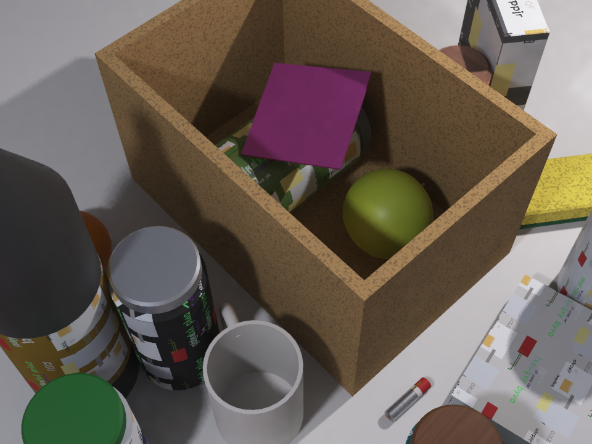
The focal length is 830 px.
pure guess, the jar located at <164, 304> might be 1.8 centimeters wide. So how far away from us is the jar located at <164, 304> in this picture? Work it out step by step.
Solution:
True span ≈ 6.7 cm
Opposite edges: (120, 317), (212, 298)
Apparent span = √((212 − 120)² + (317 − 298)²) = 94 px
Depth = focal length × true span / apparent span = 830 × 6.7 / 94 = 59.2 cm
